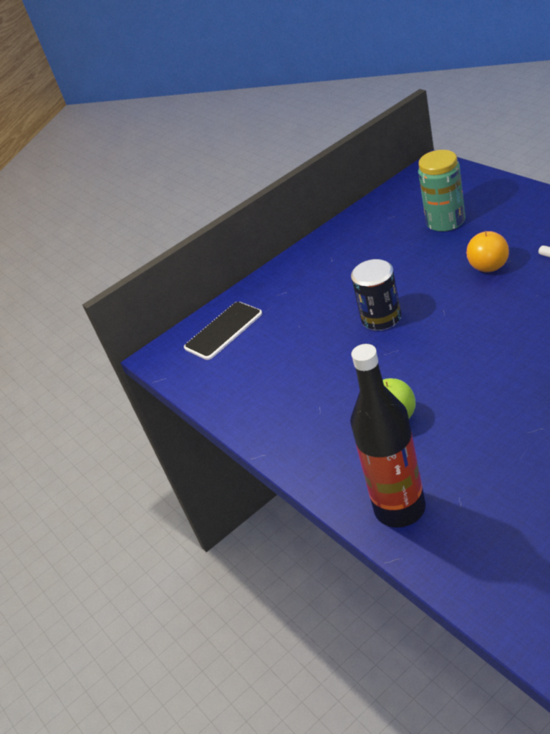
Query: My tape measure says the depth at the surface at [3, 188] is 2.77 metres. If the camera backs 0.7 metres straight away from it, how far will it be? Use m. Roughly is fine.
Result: 3.47 metres.
